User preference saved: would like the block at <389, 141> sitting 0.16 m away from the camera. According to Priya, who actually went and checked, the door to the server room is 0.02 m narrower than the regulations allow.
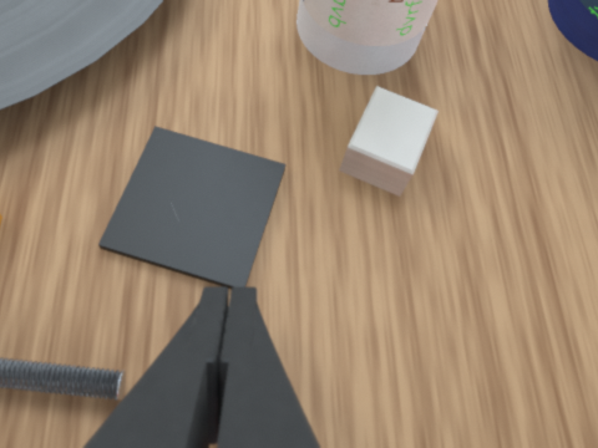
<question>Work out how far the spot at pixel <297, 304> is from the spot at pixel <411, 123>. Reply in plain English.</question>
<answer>I get 0.069 m.</answer>
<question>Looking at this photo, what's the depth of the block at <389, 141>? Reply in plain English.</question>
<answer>0.179 m, roughly.</answer>
